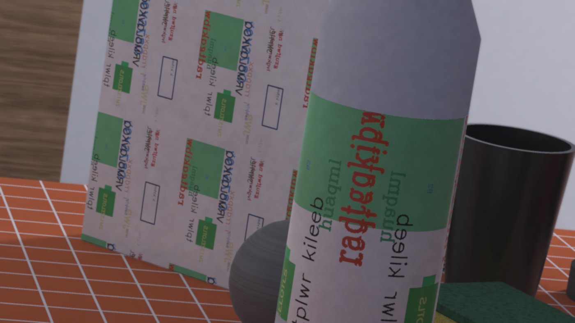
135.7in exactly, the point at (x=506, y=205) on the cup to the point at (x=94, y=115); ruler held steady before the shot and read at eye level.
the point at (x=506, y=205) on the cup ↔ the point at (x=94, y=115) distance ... 135.7in
